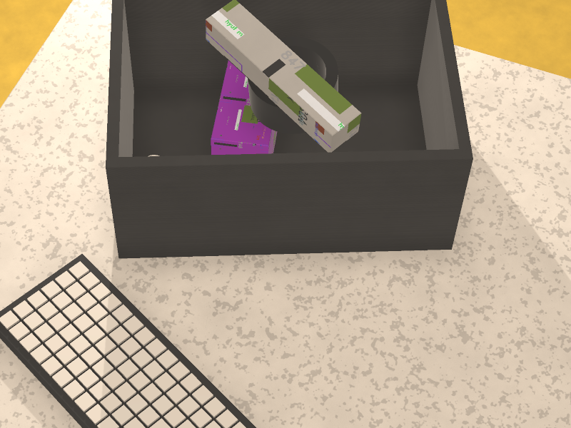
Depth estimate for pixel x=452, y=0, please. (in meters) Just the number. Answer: 2.9
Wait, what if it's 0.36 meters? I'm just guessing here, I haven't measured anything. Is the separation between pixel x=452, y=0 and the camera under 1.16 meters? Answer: No.
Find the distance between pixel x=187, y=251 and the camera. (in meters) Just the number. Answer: 1.45
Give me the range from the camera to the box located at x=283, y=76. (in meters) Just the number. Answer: 1.4
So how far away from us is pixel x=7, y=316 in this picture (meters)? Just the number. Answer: 1.39
